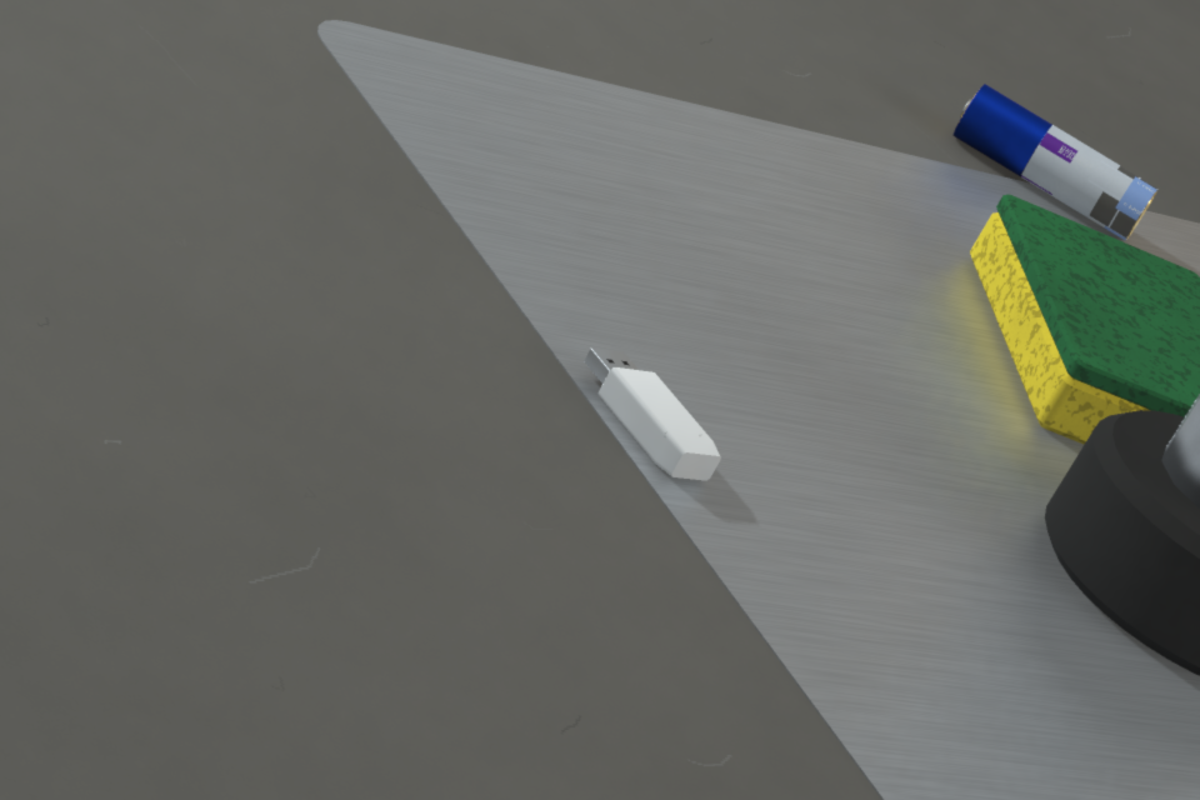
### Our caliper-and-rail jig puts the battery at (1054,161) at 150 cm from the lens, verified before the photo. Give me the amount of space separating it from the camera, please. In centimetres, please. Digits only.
150

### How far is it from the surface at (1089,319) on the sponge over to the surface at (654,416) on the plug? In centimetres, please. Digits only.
24.9

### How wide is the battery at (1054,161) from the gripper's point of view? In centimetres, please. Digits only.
2.3

